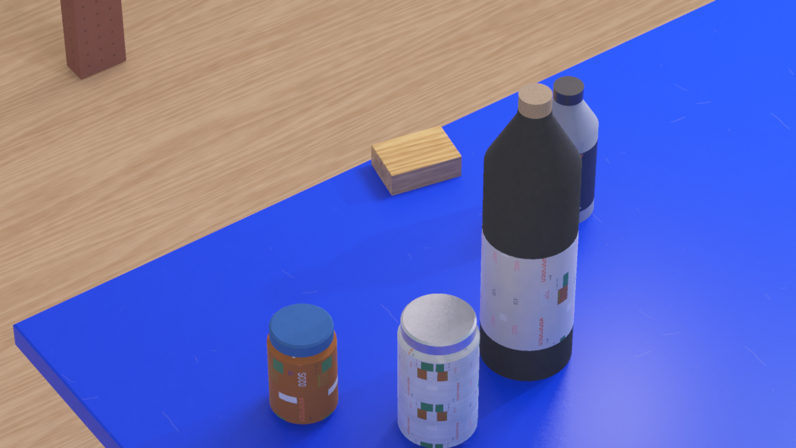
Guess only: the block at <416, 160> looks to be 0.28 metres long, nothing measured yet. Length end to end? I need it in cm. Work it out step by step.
Depth: about 284.0 cm
Endpoints: (376, 171), (456, 149)
Apparent size = sqrt((456 - 376)^2 + (171 - 149)^2) = 83 px
Focal length: about 2810 px
Real size = depth * apparent size / focal length = 284.0 * 83 / 2810 = 8.4 cm
